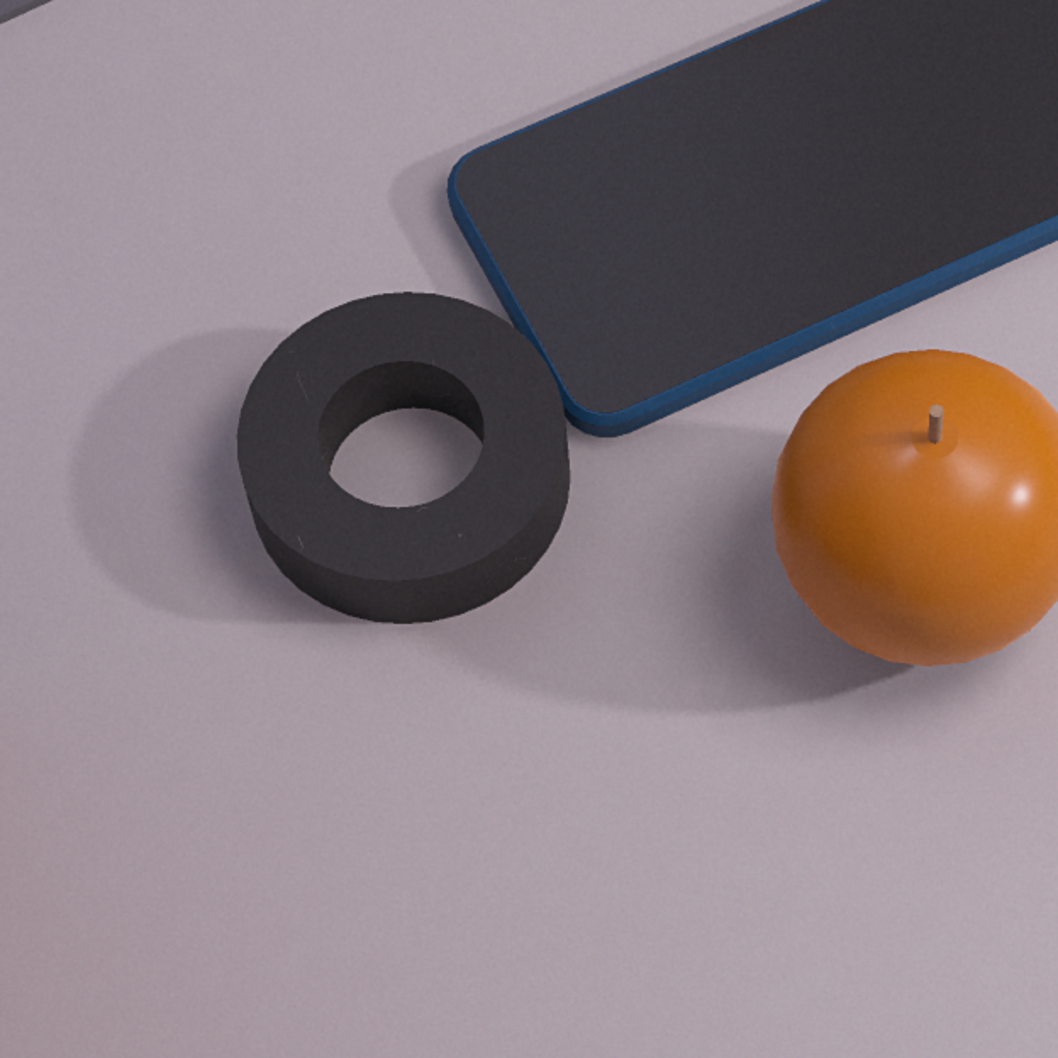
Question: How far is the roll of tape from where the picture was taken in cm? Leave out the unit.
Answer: 73.6

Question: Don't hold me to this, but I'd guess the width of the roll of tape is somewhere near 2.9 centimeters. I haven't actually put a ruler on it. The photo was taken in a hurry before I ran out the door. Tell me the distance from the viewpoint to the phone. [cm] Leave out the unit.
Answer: 76.5

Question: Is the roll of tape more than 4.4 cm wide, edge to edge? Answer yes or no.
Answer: Yes

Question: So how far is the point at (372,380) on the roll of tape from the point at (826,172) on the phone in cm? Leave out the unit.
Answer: 10.3

